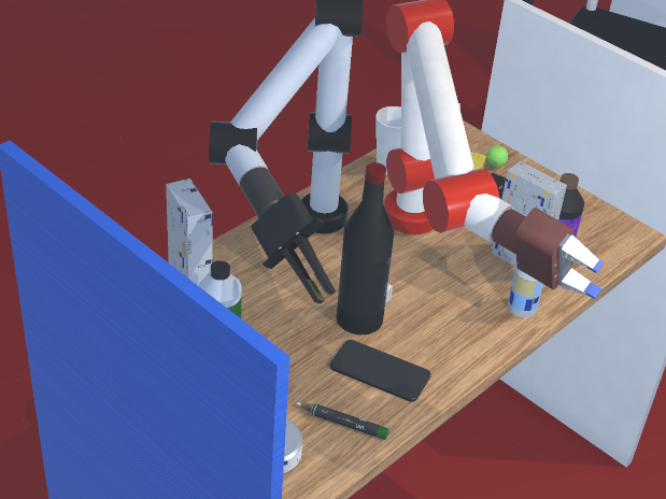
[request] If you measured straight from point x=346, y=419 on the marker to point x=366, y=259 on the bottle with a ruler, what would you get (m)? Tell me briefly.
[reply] The distance is about 0.24 metres.
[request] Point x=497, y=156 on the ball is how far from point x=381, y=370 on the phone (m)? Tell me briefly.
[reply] The distance is about 0.59 metres.
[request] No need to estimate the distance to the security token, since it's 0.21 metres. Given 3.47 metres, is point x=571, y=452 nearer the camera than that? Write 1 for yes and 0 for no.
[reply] 1
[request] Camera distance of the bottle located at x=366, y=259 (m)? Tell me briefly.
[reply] Looks like 1.79 metres.
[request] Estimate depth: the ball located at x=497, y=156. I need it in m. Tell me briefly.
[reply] 2.23 metres.
